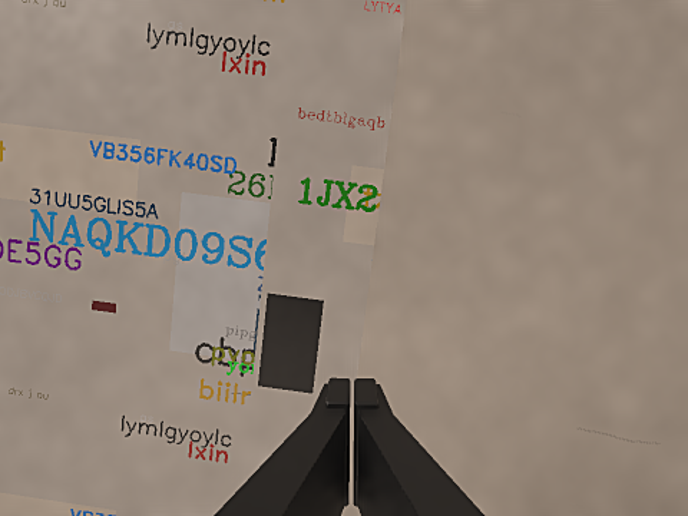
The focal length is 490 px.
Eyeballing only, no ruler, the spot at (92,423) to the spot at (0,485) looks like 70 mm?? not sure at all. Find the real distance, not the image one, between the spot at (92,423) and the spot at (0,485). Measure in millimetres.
51 mm.
